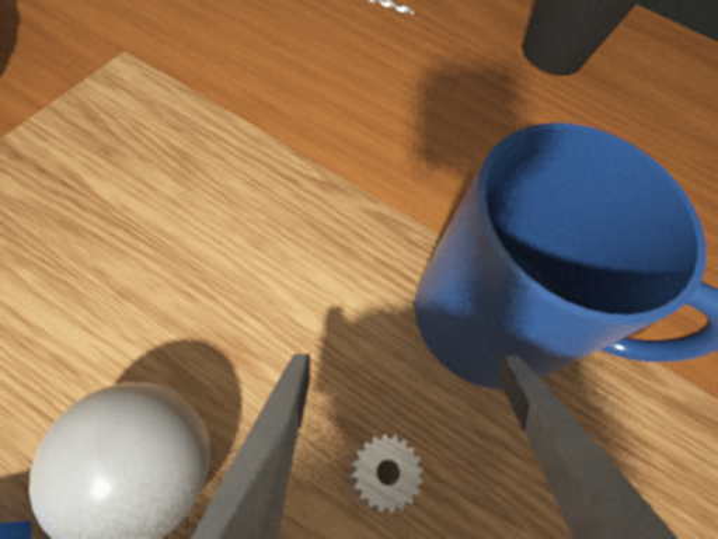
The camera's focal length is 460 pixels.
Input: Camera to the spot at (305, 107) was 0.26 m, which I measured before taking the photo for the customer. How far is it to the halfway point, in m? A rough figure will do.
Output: That would be 0.13 m.
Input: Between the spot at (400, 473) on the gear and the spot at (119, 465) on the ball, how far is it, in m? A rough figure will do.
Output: It comes to 0.09 m.
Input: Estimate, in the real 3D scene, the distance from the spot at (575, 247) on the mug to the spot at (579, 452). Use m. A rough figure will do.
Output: It comes to 0.11 m.
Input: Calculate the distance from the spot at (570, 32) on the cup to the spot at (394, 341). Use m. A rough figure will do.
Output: It comes to 0.21 m.
